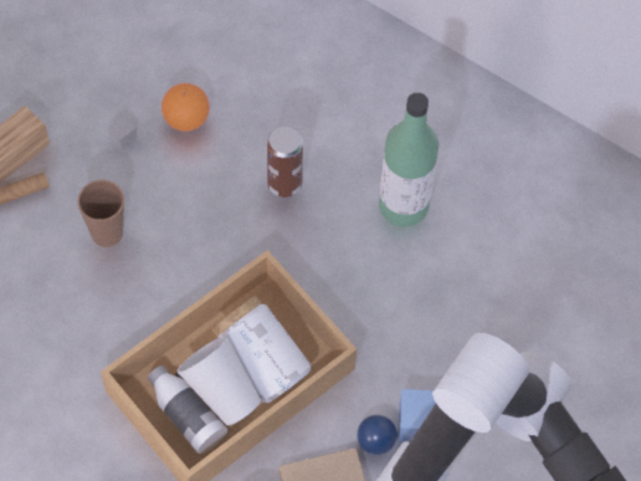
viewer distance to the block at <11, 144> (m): 2.64
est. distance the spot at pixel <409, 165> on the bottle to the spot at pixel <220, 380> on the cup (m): 0.4
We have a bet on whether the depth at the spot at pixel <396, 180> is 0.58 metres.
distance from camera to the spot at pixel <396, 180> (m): 2.53
